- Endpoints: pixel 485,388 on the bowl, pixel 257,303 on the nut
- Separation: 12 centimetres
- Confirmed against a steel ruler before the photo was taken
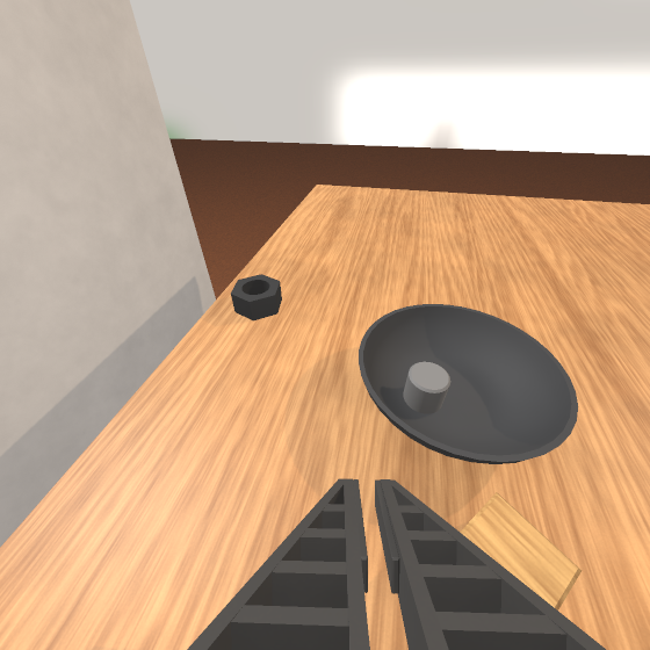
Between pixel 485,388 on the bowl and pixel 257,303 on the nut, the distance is 12 centimetres.
